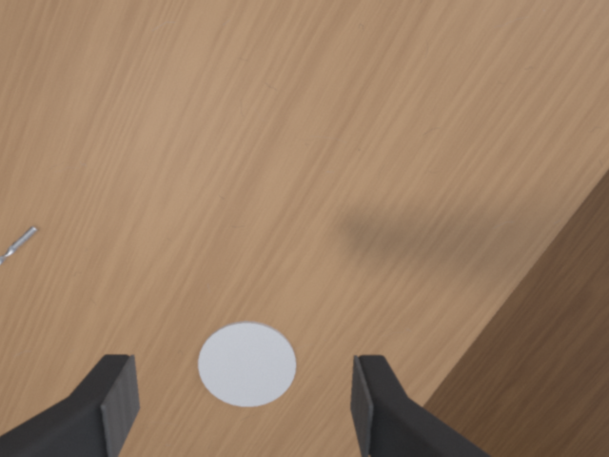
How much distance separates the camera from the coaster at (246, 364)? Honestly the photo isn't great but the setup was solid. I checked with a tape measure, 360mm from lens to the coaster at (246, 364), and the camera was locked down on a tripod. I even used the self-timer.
360mm

